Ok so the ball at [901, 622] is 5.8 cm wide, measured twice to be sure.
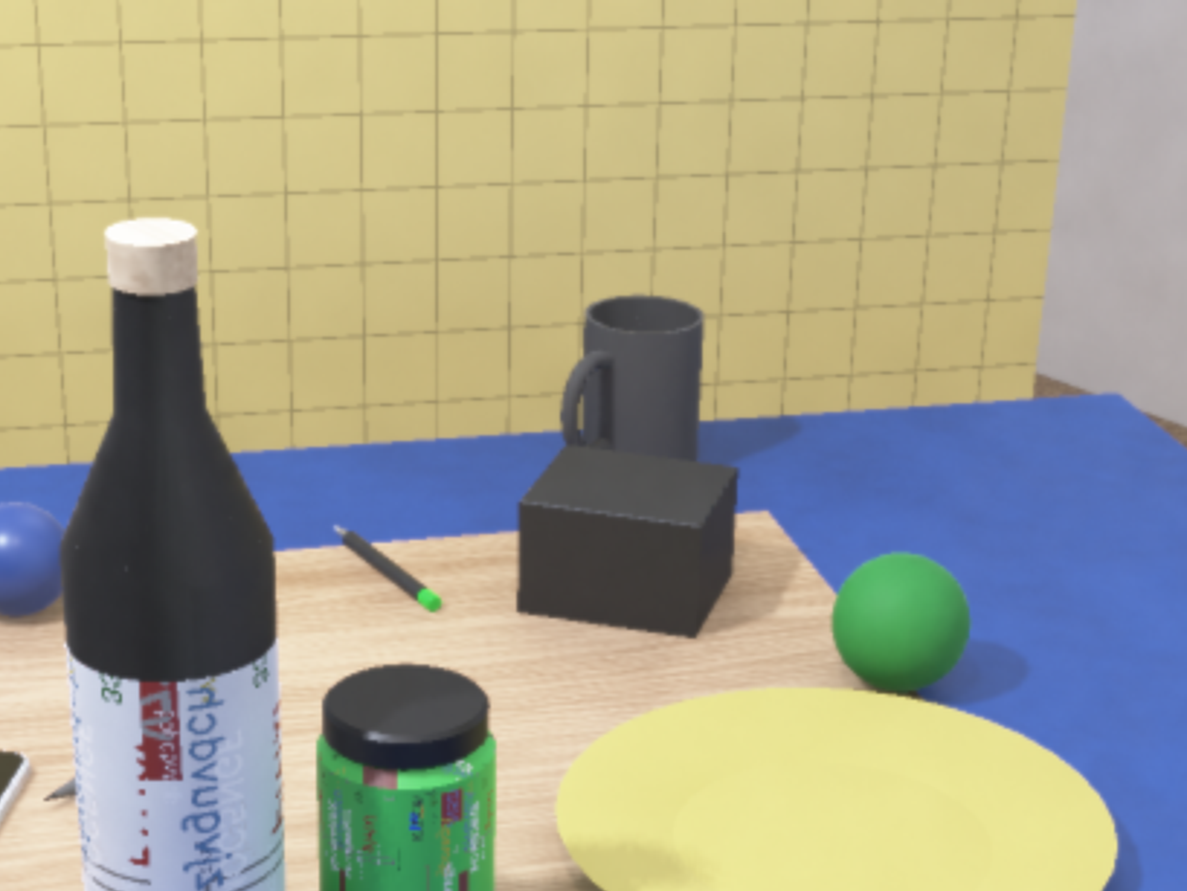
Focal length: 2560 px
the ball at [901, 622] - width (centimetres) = 5.8
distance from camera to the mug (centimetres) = 129
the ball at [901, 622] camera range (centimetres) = 108.4
